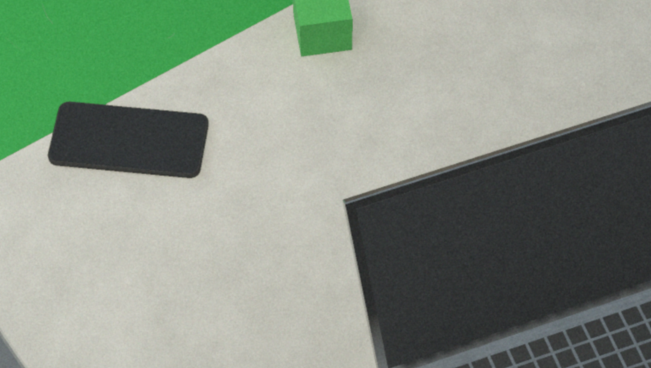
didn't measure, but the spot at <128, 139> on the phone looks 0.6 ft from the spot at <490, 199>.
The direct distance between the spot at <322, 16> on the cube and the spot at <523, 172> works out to 1.1 ft.
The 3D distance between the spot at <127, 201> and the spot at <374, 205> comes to 1 ft.
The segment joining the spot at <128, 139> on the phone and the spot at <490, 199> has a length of 1.3 ft.
